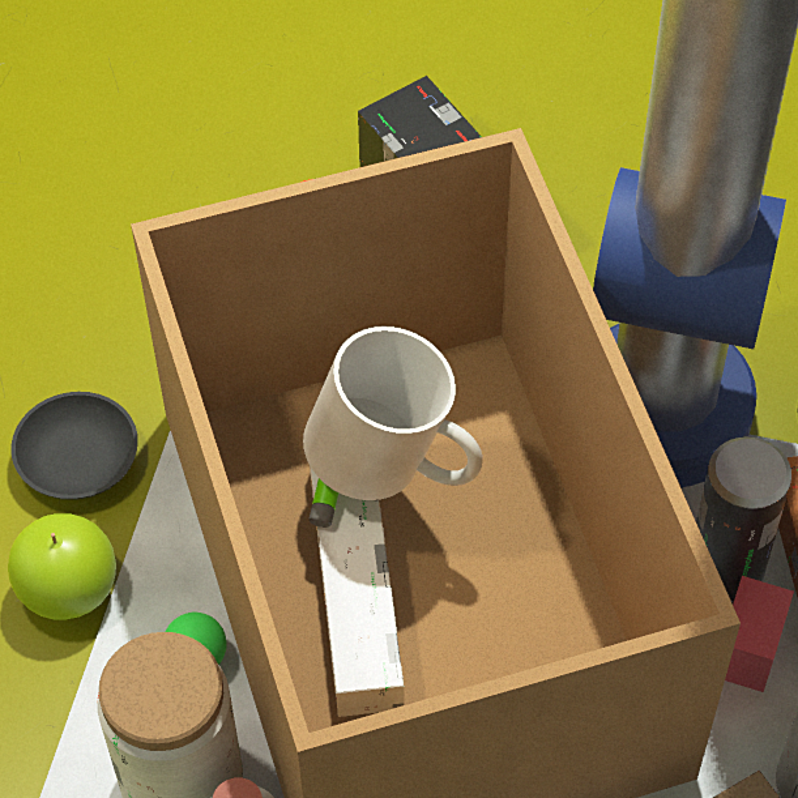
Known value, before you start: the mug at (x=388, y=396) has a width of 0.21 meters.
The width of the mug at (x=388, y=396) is 0.21 meters.
